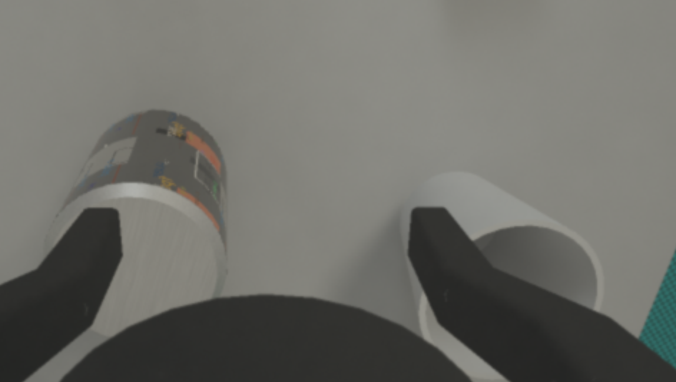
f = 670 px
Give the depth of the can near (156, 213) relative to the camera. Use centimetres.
Estimated at 25.2 cm.
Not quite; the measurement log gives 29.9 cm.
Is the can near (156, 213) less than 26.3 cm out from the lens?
nope
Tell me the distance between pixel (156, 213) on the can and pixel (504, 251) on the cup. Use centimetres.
25.7 cm
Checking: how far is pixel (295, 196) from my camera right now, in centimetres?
It's 44.9 cm away.
